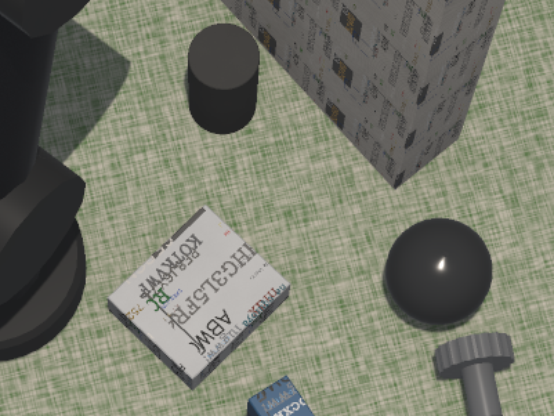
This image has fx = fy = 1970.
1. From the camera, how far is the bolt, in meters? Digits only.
1.21
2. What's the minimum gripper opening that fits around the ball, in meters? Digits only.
0.065
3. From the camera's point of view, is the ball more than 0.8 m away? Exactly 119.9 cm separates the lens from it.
Yes
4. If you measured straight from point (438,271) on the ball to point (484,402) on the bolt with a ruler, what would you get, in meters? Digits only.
0.086
